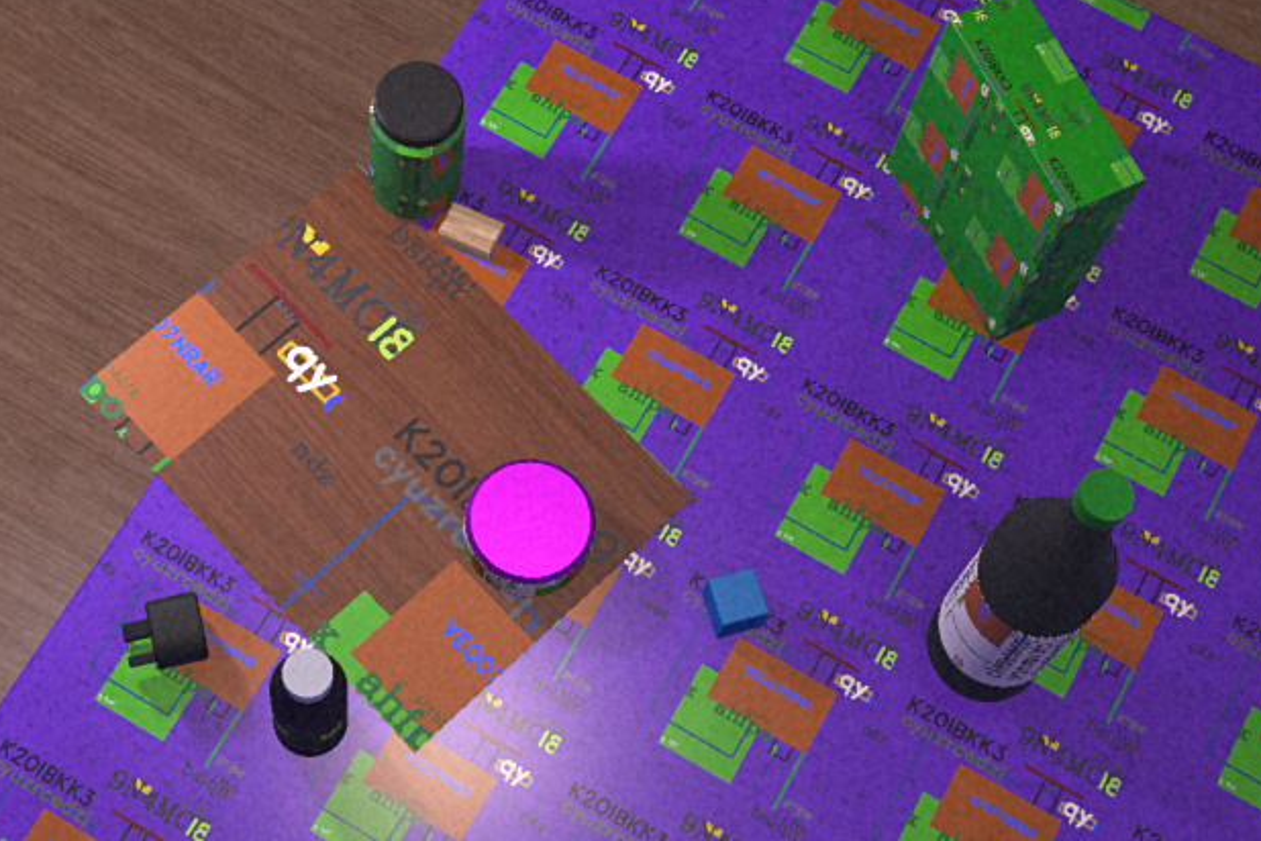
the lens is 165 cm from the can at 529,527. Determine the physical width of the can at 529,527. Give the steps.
Depth ≈ 165.0 cm, as given
Opposite edges: (464, 527), (594, 527)
Size in the image = 594 - 464 = 130 px
Focal length ≈ 2560 px
True size = depth × size in the image / focal length = 165.0 × 130 / 2560 = 8.4 cm
